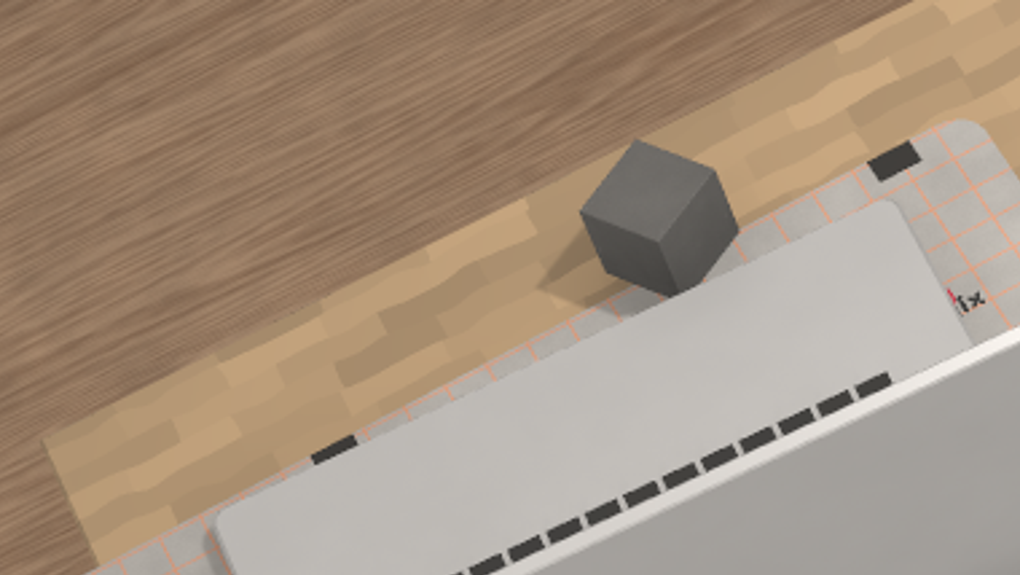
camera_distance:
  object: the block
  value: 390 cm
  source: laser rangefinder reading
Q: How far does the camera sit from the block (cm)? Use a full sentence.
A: The block has a depth from the camera of 390 cm.
